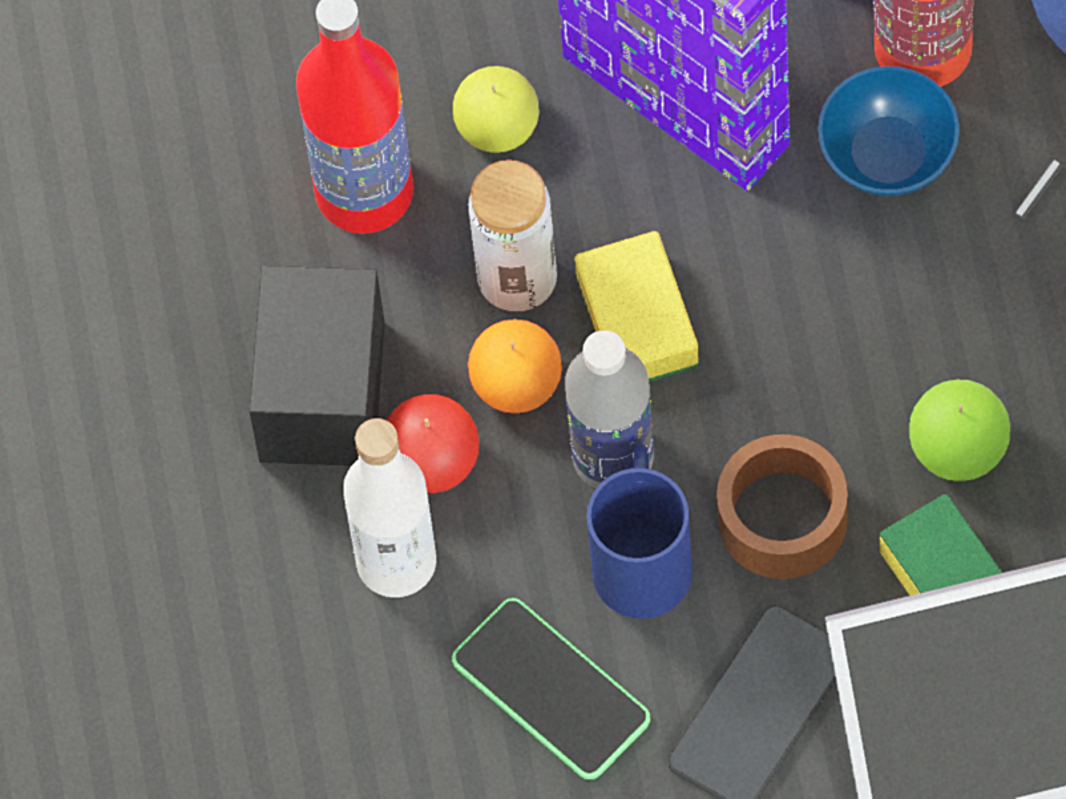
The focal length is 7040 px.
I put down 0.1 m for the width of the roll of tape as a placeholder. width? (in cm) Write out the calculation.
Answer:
Depth: about 526.1 cm
Edges: (718, 506), (847, 506)
Size in pixels = 847 - 718 = 129 px
Physical size = depth * size in pixels / focal length = 526.1 * 129 / 7040 = 9.6 cm
